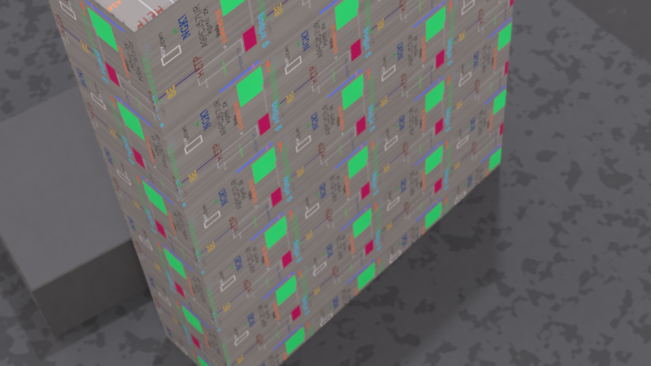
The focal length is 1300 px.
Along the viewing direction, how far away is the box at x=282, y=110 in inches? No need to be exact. 21
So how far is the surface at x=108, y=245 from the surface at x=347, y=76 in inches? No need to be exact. 7
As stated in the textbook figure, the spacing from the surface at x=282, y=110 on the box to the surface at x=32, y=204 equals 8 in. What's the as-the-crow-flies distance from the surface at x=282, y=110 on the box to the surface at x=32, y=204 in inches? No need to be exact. 8
